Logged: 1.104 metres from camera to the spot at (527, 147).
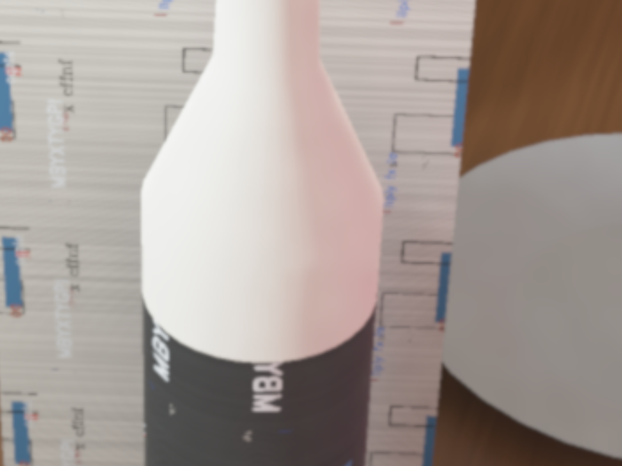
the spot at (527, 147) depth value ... 1.104 metres.
